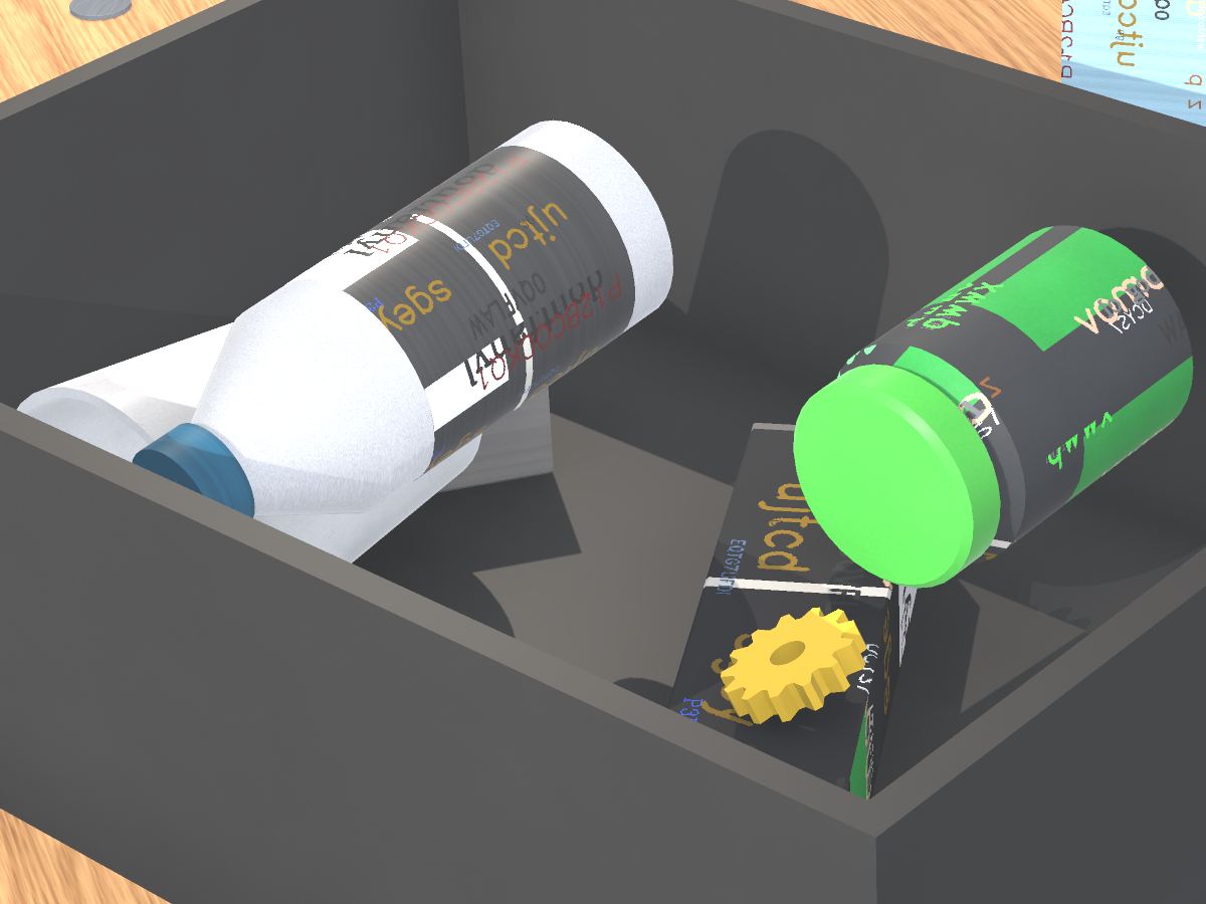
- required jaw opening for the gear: 35mm
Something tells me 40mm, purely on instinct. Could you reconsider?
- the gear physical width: 35mm
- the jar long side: 109mm
